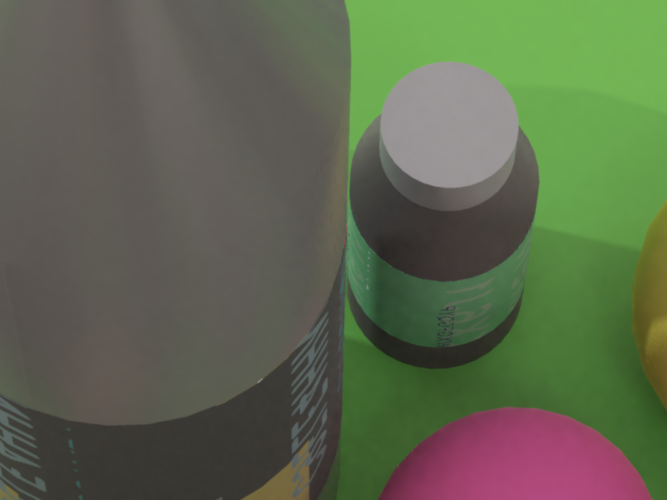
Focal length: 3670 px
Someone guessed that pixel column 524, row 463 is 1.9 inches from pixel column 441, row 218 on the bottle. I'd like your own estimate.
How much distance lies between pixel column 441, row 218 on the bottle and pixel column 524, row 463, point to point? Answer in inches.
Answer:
2.2 inches
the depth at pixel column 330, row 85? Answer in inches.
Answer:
25.3 inches
